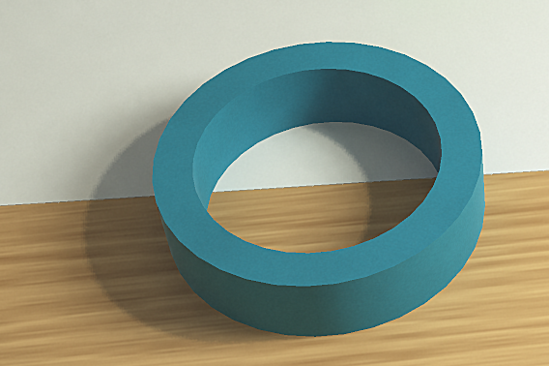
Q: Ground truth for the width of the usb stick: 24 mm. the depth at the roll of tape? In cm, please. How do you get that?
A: True span ≈ 9.8 cm
Edges: (157, 203), (482, 175)
Span in the image = √((482 - 157)² + (203 - 175)²) = 326 px
Focal length ≈ 1620 px
Depth = focal length · true span / span in the image = 1620 · 9.8 / 326 = 48.7 cm
